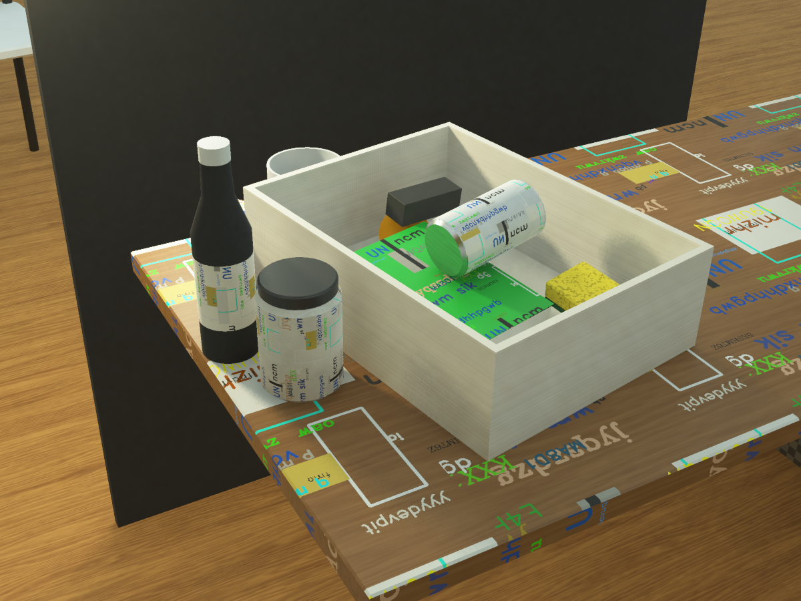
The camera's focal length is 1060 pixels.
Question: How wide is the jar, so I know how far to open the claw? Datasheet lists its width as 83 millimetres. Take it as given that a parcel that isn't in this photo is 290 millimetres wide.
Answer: 83 millimetres

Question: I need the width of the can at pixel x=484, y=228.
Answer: 67 millimetres

